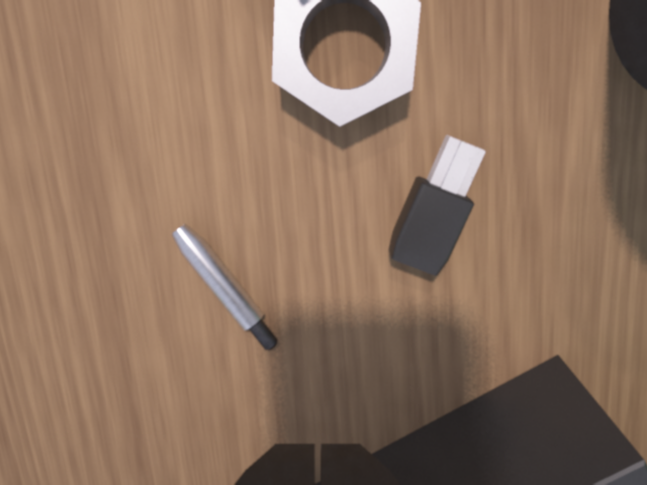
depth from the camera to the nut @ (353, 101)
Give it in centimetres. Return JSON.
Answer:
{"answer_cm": 16}
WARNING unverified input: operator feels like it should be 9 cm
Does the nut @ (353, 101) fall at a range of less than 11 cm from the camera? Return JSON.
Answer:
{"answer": false}
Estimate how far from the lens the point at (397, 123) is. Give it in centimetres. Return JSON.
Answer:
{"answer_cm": 18}
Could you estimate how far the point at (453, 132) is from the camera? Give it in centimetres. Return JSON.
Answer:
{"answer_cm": 18}
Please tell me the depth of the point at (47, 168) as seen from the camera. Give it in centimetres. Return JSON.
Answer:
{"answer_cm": 19}
